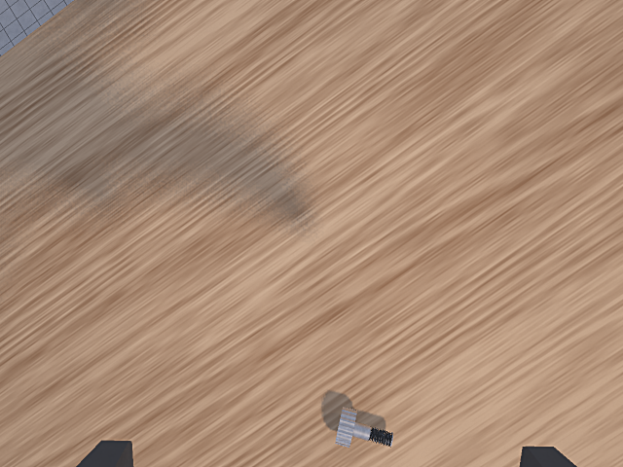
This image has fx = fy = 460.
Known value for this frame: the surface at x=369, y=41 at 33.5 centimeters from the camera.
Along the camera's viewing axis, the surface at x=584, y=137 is 30.7 centimeters out.
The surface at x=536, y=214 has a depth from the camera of 30.5 centimeters.
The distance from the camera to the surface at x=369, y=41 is 33.5 centimeters.
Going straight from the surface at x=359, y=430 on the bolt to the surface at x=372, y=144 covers 18.8 centimeters.
